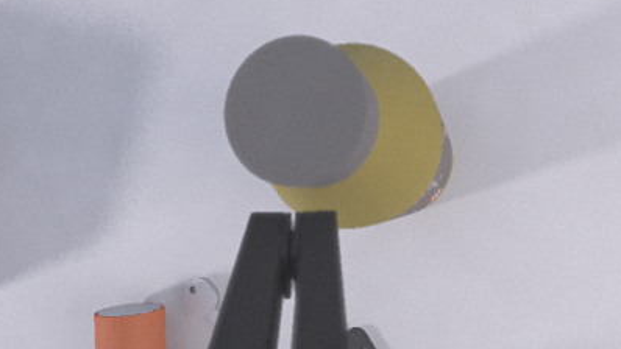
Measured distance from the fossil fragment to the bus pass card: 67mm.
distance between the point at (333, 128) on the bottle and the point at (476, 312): 152mm
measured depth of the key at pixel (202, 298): 248mm
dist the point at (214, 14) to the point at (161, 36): 33mm
